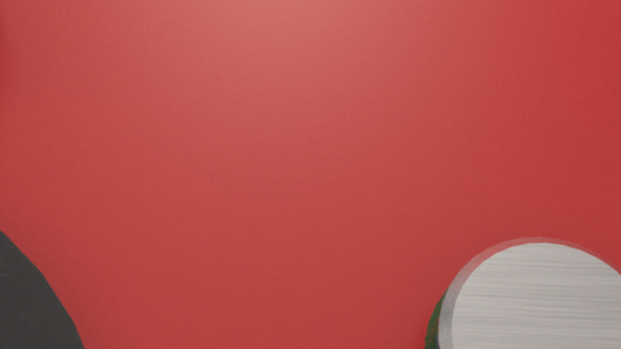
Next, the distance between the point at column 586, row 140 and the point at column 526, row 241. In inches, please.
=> 3.2
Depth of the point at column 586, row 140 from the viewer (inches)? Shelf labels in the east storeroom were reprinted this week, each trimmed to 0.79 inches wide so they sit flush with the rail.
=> 20.6
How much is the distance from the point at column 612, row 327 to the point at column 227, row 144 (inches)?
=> 6.7
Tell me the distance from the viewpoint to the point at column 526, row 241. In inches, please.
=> 18.2
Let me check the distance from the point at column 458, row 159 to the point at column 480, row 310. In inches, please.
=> 3.4
